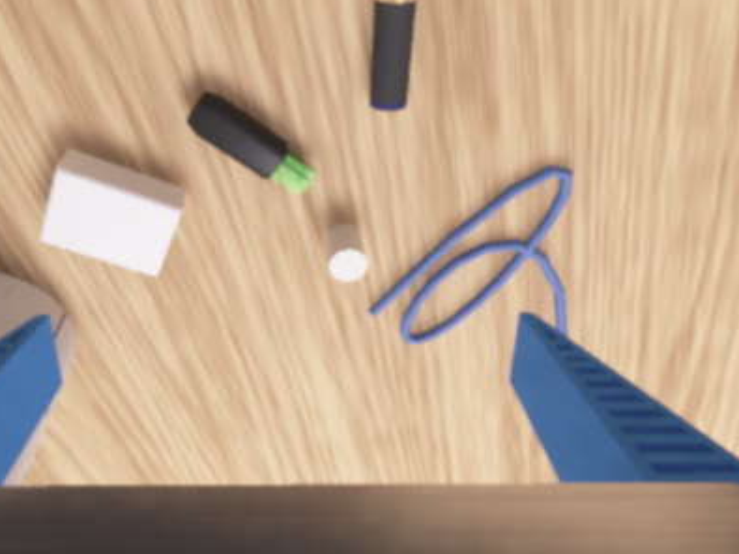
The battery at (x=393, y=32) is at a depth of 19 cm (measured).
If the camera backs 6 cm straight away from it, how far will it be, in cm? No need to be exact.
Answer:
25 cm.
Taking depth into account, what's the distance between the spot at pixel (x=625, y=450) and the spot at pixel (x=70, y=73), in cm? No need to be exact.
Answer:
About 20 cm.
